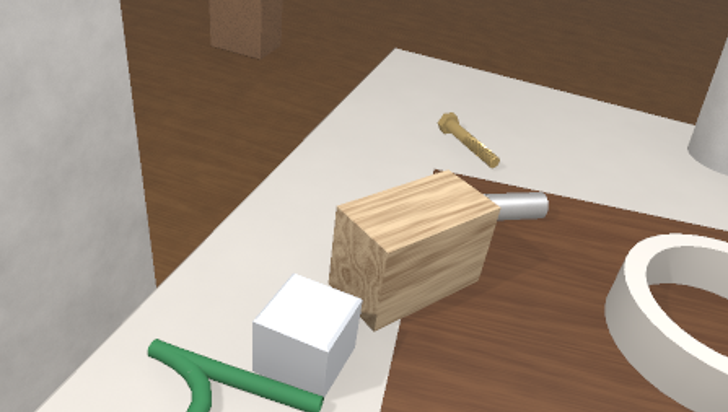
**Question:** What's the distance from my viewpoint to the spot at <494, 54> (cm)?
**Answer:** 228.9 centimeters

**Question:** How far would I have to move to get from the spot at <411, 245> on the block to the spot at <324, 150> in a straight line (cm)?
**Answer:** 14.7 centimeters

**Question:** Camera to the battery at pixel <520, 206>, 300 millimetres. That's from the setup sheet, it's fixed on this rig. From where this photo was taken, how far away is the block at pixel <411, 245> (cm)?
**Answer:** 21.7 centimeters

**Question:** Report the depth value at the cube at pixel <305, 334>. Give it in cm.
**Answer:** 19.3 centimeters

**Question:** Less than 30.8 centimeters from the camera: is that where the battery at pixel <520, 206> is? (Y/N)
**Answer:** Y

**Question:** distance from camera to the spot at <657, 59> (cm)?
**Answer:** 238 centimeters

